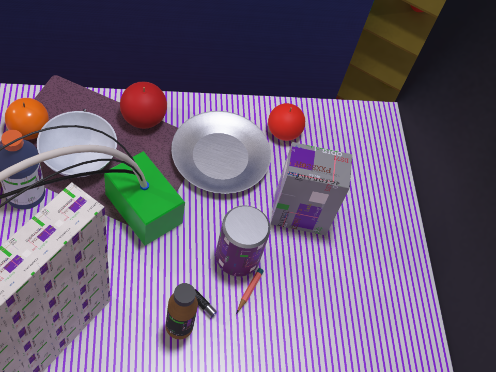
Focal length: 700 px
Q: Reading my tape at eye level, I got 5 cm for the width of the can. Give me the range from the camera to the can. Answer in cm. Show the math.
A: Physical size = 5.0 cm (from the question)
Edge pixels: (219, 233), (264, 248)
Size in the image = sqrt((264 - 219)^2 + (248 - 233)^2) = 47 px
Depth = focal length * physical size / size in the image = 700 * 5.0 / 47 = 74.5 cm
